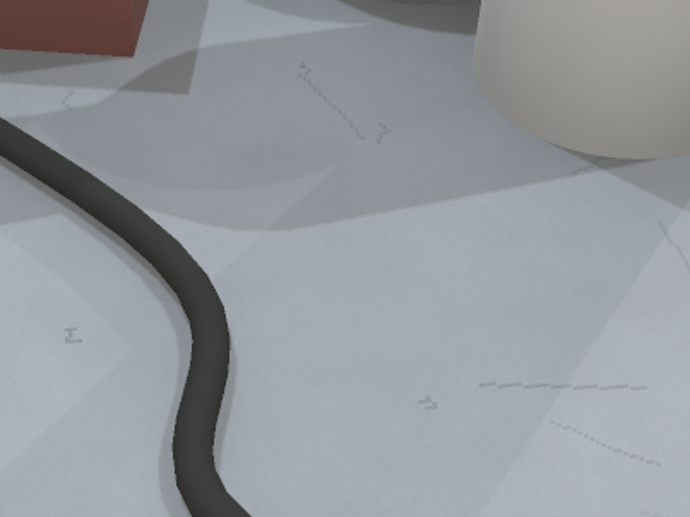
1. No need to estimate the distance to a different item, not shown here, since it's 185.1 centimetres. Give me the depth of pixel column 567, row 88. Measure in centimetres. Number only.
26.9
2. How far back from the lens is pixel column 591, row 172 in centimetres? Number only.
27.3
